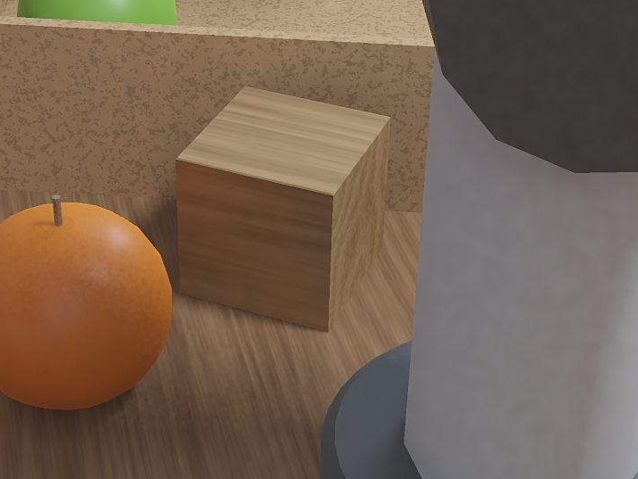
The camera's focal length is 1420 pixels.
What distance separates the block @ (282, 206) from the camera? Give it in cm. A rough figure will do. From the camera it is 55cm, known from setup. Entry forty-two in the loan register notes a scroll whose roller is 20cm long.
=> 55cm
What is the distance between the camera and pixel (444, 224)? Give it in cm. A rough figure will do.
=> 40cm
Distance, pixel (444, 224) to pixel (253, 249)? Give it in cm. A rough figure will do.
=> 18cm
